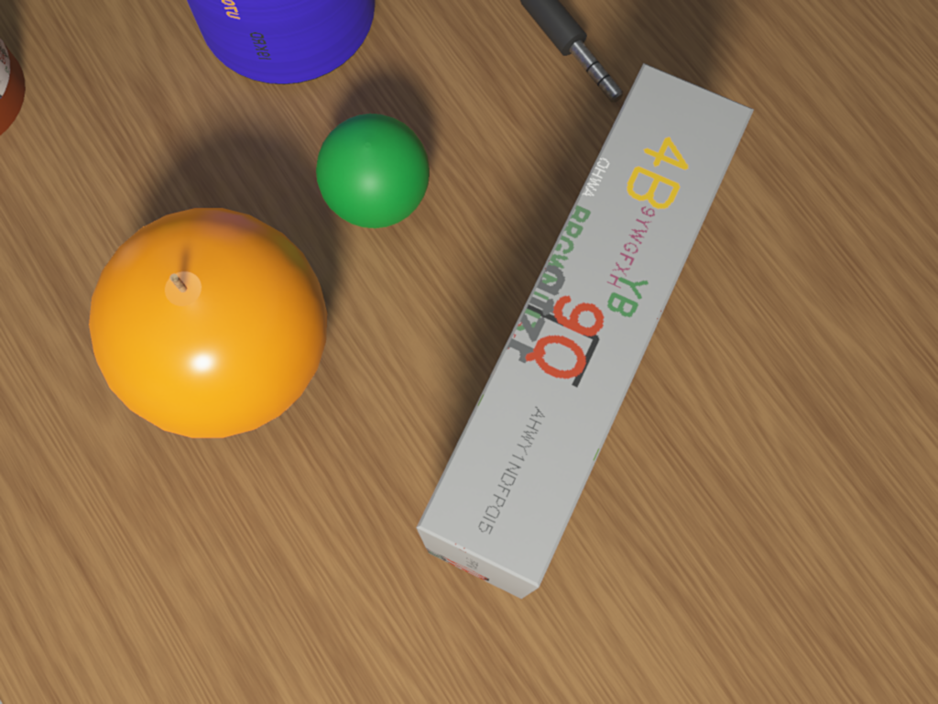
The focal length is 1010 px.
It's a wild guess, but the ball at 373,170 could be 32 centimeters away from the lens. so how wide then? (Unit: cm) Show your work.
Depth ≈ 37.3 cm
Opposite edges: (316, 170), (429, 170)
Span in the image = 429 - 316 = 113 px
Physical span = depth · span in the image / focal length = 37.3 · 113 / 1010 = 4.2 cm
